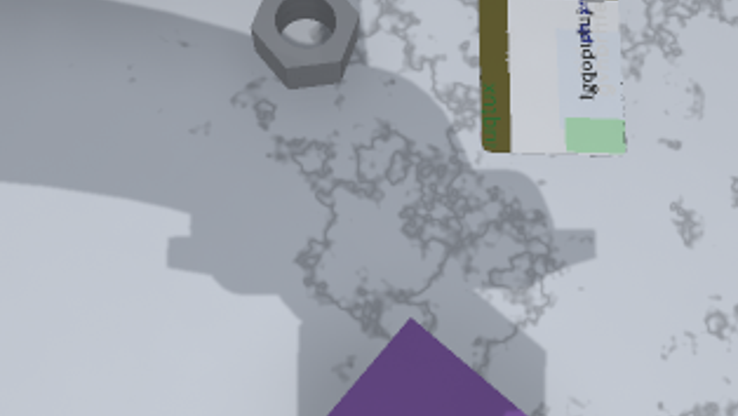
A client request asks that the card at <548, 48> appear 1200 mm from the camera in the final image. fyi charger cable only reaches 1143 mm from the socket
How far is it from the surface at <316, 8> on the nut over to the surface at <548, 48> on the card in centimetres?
8.6 centimetres
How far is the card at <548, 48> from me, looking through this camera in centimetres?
28.6 centimetres
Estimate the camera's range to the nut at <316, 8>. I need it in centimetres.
27.6 centimetres
